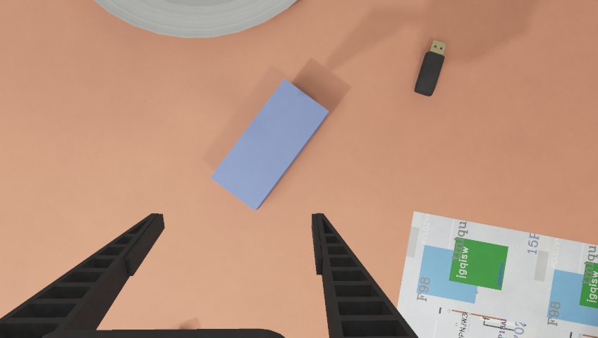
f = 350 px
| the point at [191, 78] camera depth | 30.7 cm. |
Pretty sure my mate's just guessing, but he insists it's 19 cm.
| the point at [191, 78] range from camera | 30.7 cm. |
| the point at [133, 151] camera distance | 30.5 cm. |
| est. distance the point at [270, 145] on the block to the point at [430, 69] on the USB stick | 15.1 cm. |
